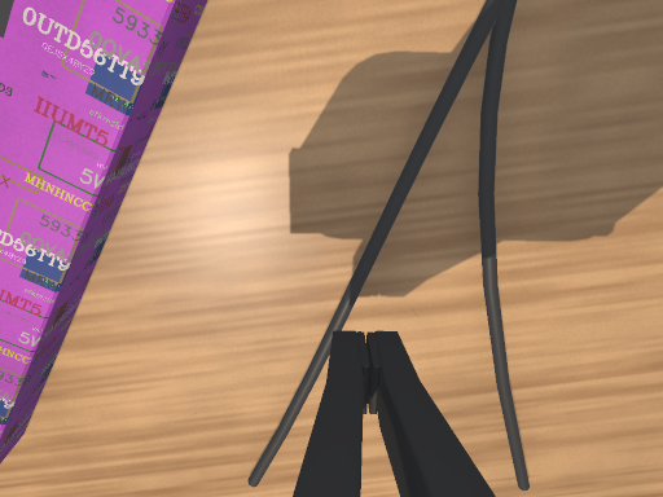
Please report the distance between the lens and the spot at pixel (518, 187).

5.6 inches

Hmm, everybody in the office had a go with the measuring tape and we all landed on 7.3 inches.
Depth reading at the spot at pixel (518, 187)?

7.3 inches

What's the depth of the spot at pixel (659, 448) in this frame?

9.7 inches

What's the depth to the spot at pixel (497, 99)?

6.5 inches

